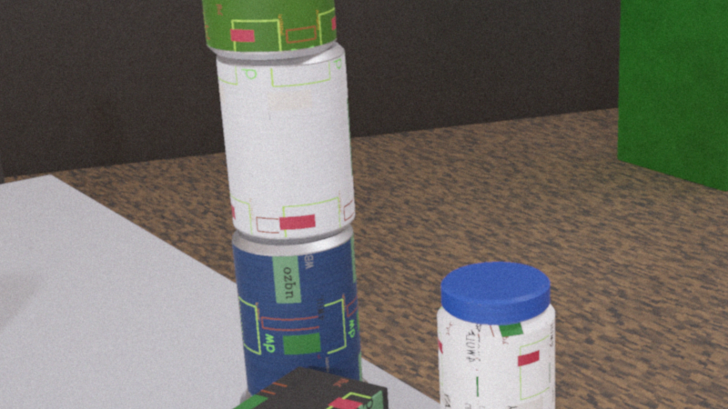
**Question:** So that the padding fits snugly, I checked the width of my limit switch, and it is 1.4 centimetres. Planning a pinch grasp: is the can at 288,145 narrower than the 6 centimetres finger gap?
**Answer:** Nope.

